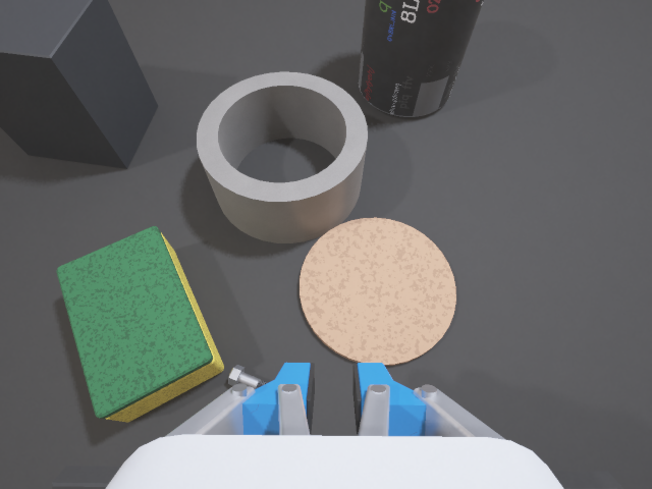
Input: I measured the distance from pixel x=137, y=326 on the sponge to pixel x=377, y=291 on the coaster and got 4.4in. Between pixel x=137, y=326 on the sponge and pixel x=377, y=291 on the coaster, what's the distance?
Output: 4.4in
